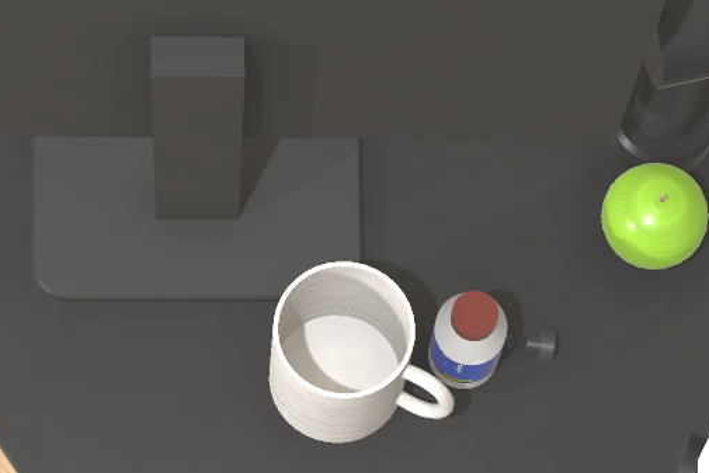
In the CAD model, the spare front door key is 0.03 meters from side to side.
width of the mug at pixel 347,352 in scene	0.1 meters
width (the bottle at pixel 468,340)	0.04 meters
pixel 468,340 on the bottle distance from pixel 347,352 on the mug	0.11 meters
